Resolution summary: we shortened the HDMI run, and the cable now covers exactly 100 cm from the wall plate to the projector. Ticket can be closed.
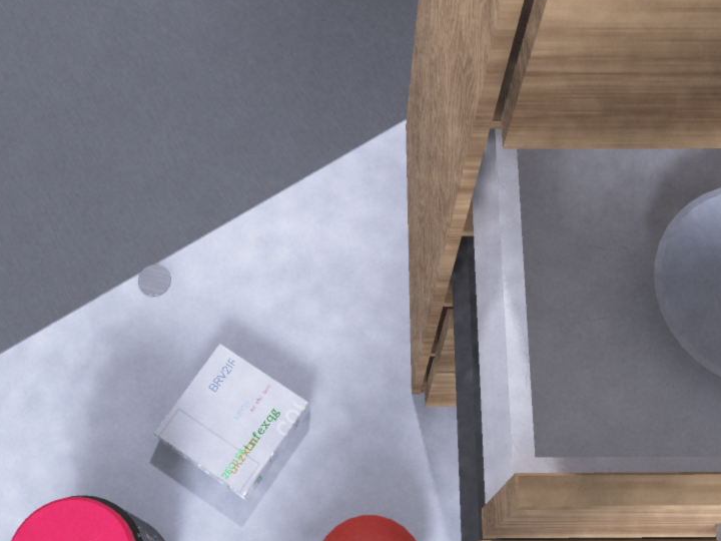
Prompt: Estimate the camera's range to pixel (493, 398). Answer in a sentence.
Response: It's about 42.7 cm away.

